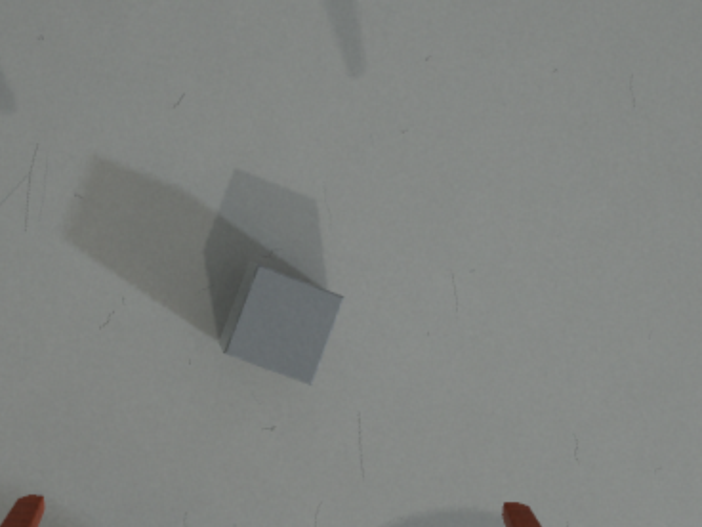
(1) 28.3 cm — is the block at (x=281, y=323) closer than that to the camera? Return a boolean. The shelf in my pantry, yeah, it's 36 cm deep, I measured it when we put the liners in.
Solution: true
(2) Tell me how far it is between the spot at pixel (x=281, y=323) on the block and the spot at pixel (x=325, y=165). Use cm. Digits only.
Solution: 5.2
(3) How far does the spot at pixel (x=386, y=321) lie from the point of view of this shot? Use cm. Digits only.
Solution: 24.9
